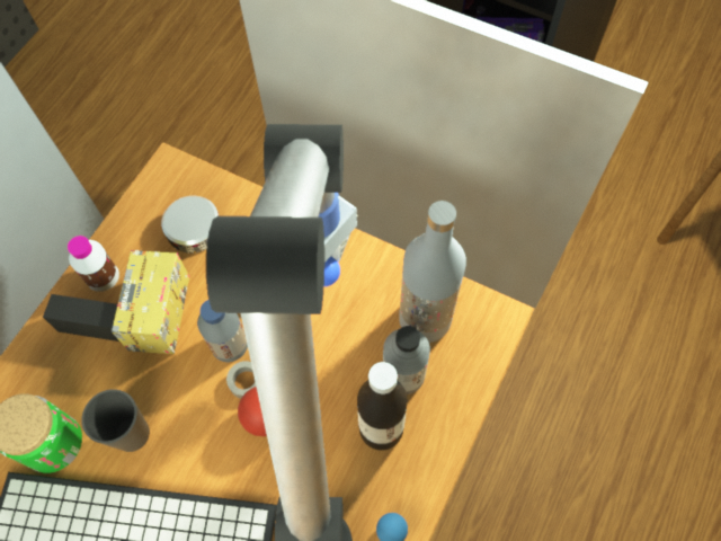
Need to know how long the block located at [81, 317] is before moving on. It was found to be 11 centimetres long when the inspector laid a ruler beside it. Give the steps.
Real size = 11.0 cm (from the question)
So the length is 11.0 cm.
